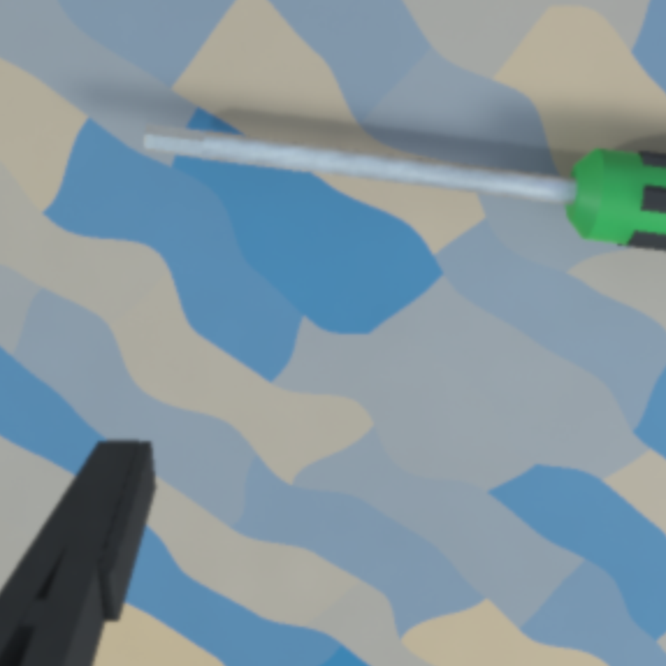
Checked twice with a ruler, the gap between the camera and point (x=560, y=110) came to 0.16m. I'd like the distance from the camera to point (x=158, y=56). 0.157m
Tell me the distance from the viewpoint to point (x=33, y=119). 0.161m
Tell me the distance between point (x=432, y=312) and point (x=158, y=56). 0.051m
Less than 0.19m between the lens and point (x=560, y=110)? yes
